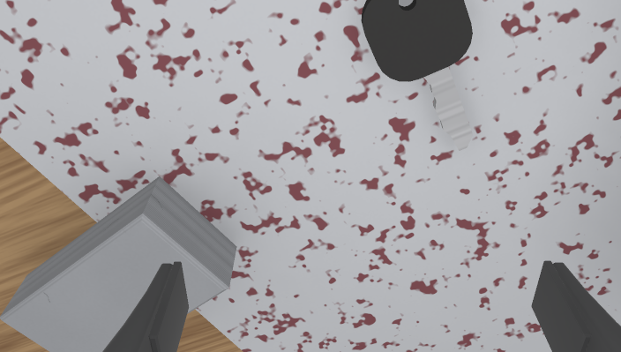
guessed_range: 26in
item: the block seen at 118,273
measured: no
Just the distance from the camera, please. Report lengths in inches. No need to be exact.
About 6in.

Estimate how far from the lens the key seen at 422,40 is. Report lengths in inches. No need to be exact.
About 5in.

